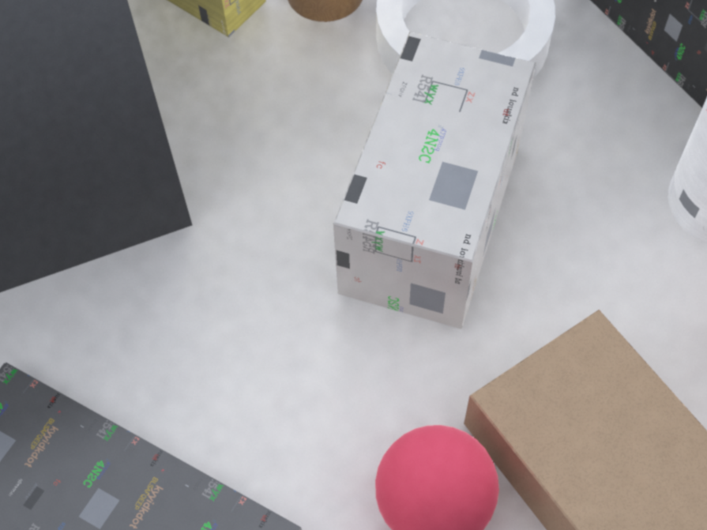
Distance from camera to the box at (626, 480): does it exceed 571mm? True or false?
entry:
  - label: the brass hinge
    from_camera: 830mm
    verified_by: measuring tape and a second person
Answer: False
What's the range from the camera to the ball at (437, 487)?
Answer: The z-distance from the camera to the ball at (437, 487) is 464mm.
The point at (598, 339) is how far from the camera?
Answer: The camera sees the point at (598, 339) at a depth of 516mm.
